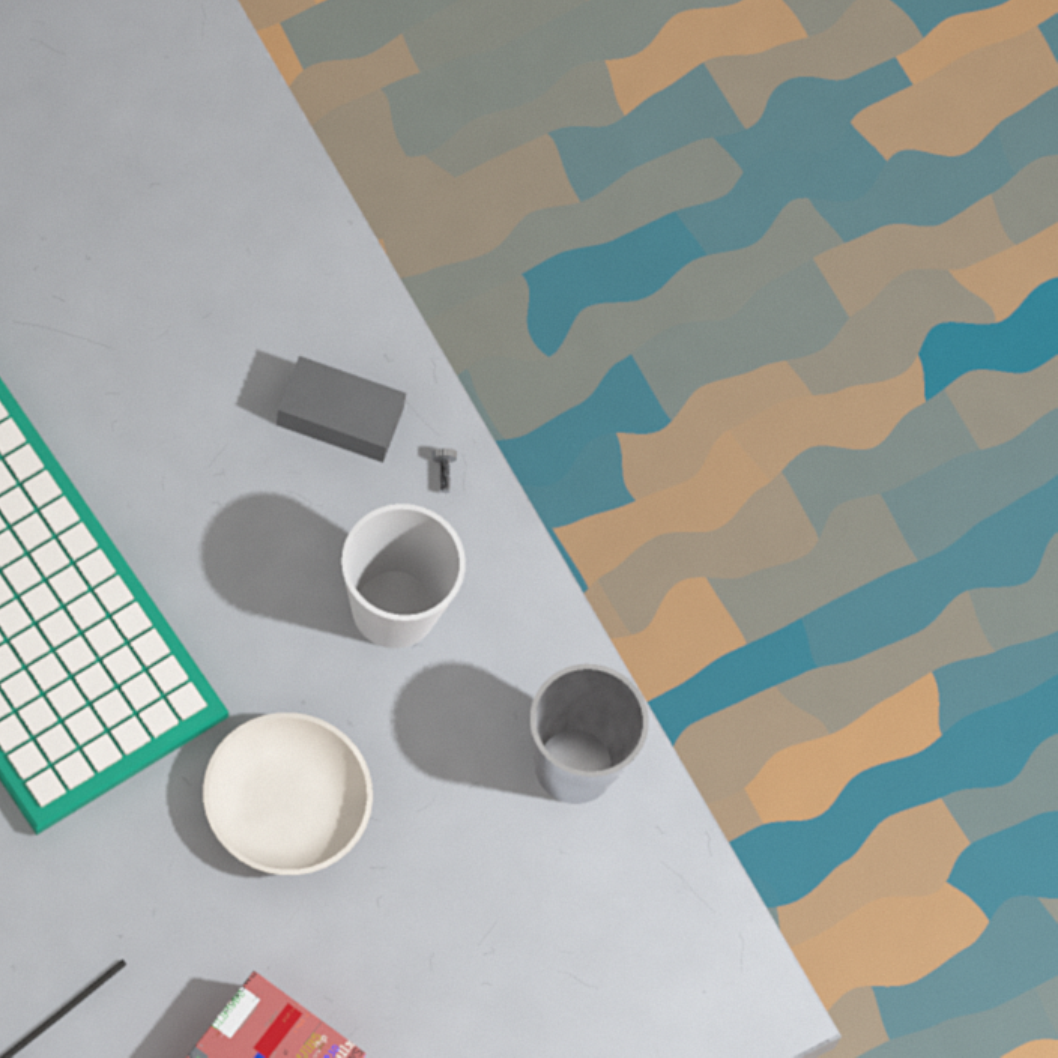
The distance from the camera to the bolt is 3.2 meters.
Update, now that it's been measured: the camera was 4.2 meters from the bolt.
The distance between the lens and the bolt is 4.2 meters.
